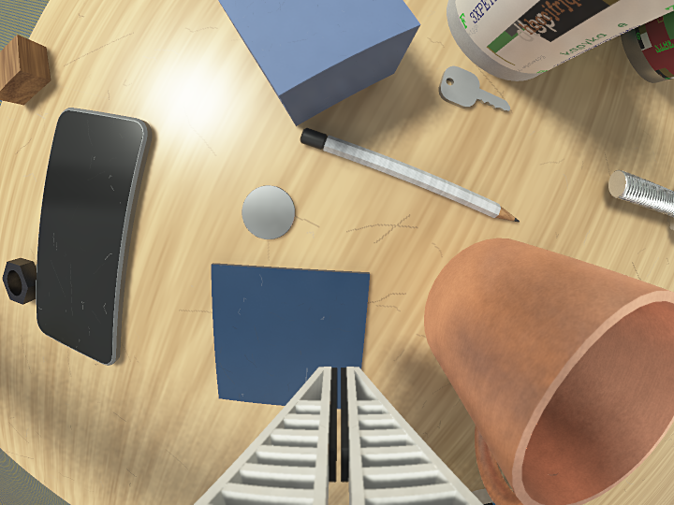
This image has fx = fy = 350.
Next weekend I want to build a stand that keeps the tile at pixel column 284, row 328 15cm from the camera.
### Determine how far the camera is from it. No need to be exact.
17cm

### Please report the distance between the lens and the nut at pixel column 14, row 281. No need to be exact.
16cm

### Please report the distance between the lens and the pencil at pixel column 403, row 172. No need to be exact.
15cm

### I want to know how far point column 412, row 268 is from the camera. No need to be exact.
17cm

